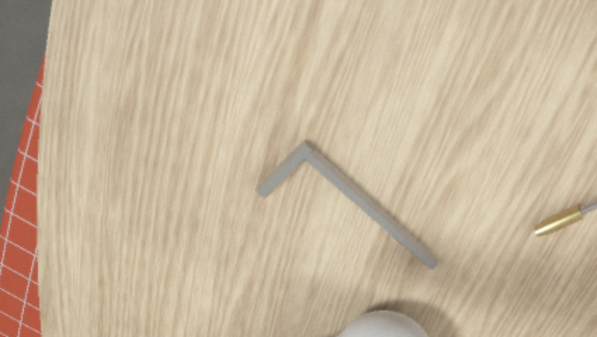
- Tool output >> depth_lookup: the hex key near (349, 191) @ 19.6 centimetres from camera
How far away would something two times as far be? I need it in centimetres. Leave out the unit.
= 39.2
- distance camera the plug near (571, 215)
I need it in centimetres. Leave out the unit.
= 18.9
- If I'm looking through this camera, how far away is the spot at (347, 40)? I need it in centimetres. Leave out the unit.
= 17.9
